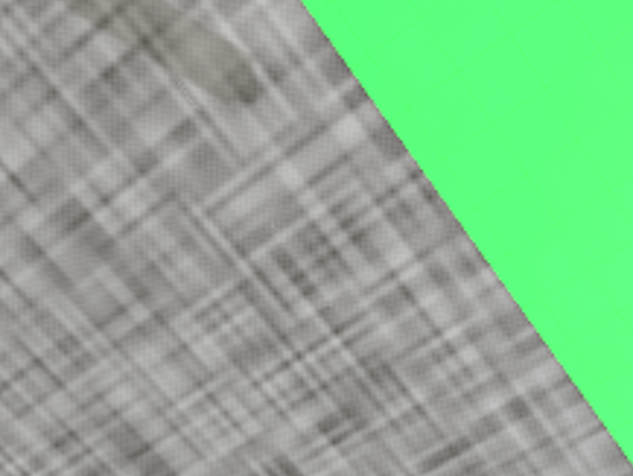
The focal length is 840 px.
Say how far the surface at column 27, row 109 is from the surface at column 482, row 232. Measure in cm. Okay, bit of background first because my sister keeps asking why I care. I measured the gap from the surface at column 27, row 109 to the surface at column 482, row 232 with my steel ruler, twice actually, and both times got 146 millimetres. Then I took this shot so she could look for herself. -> 14.6
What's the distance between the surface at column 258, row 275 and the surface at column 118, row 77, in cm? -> 7.3
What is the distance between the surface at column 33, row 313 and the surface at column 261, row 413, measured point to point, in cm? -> 8.4
